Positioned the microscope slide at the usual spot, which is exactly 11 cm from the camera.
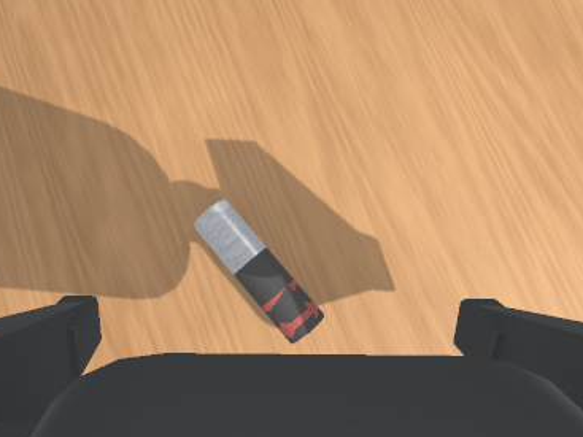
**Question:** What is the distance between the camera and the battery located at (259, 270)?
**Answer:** 12.7 cm

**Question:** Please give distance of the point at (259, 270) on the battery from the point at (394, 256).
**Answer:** 4.7 cm

